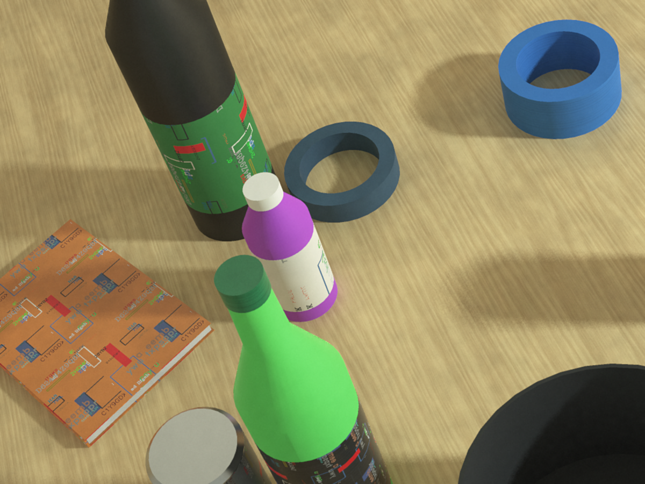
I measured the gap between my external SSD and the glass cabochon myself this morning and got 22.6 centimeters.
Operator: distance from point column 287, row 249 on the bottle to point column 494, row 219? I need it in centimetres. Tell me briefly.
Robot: Somewhere around 20.4 centimeters.
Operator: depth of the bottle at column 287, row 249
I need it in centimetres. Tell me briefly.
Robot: 100.7 centimeters.
